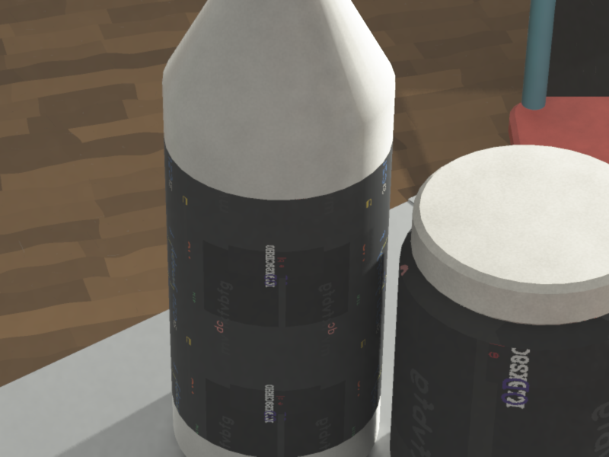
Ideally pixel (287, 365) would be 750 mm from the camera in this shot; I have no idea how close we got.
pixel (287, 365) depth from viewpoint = 639 mm
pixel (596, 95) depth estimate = 3009 mm
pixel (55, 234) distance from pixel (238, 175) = 2435 mm
